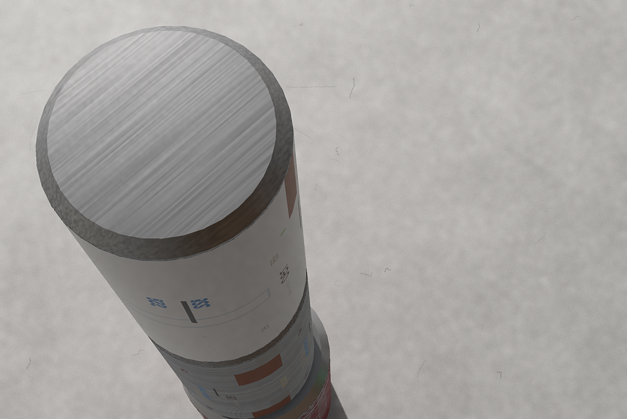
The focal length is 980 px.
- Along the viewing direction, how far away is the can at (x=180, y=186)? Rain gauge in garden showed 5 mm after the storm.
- Approx. 242 mm
